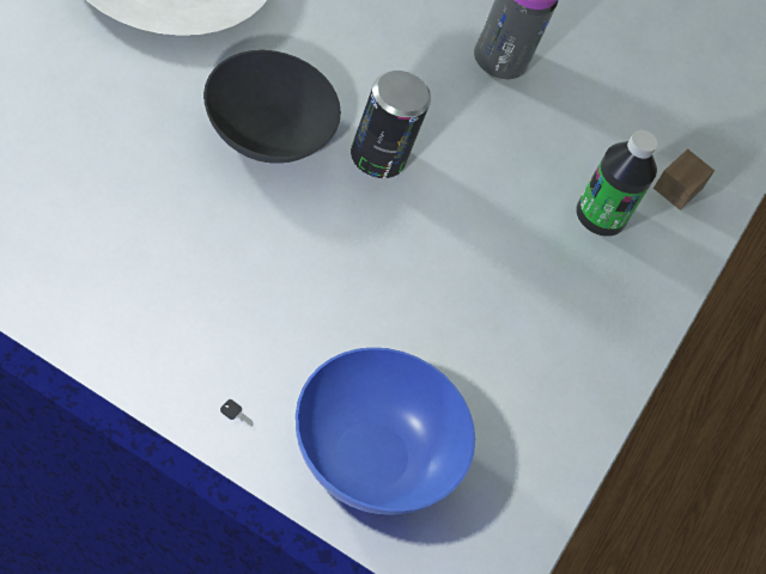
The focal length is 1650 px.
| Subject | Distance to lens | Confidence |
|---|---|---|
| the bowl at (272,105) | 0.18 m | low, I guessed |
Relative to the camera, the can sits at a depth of 1.81 m.
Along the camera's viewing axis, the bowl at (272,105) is 1.91 m out.
